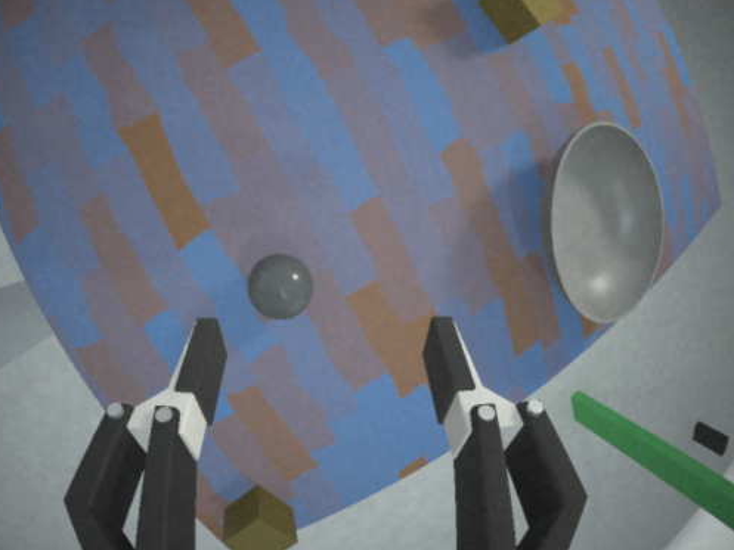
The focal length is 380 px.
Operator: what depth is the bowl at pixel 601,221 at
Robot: 304 mm
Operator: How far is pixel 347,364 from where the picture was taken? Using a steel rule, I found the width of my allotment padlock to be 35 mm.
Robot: 259 mm
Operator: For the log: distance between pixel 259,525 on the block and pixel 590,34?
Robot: 523 mm
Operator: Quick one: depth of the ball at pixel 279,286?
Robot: 199 mm
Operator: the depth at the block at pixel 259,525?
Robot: 217 mm
